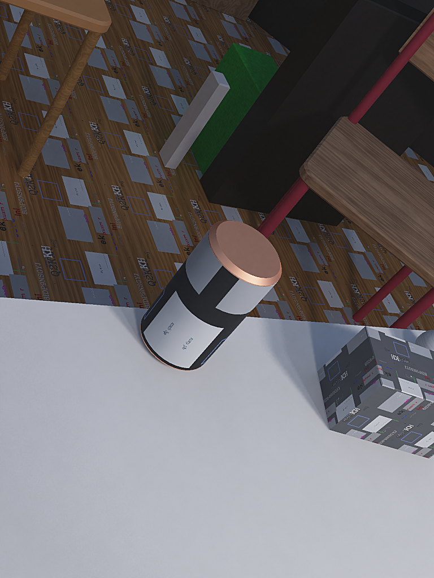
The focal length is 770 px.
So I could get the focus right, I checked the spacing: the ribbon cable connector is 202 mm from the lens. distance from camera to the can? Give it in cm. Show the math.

Real size ~ 6.4 cm
Edges: (179, 269), (240, 323)
Size in the image = sqrt((240 - 179)**2 + (323 - 269)**2) = 81 px
Depth = focal length * real size / size in the image = 770 * 6.4 / 81 = 60.8 cm
